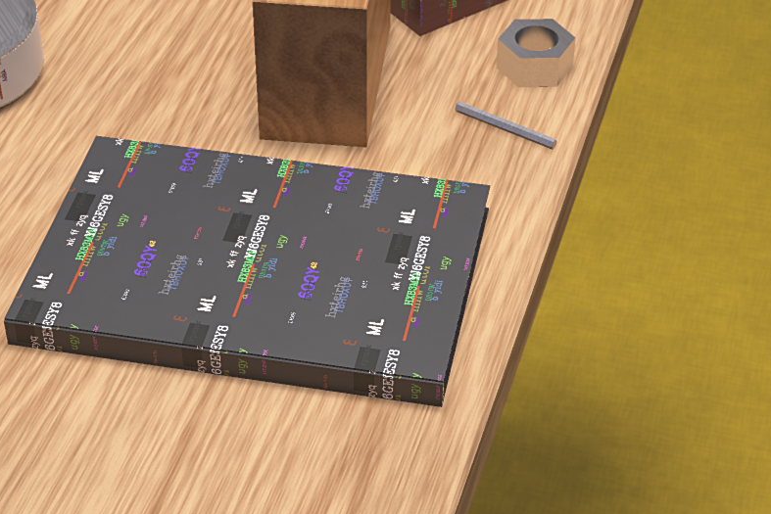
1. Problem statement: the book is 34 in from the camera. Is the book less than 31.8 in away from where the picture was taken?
No
